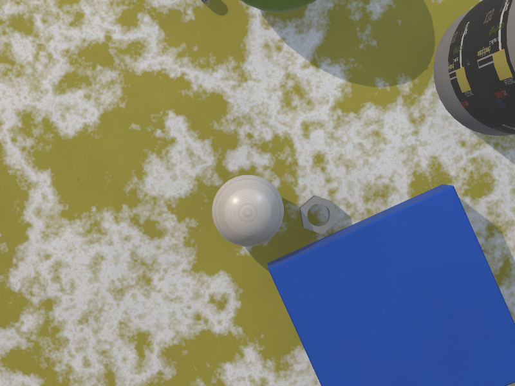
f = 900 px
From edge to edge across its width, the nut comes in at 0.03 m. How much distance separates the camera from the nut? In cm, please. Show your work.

Real size: about 3.0 cm (your figure)
Opposite edges: (299, 208), (337, 221)
Size in the image = sqrt((337 - 299)^2 + (221 - 208)^2) = 40 px
Distance from the camera = focal length * real size / size in the image = 900 * 3.0 / 40 = 67.5 cm
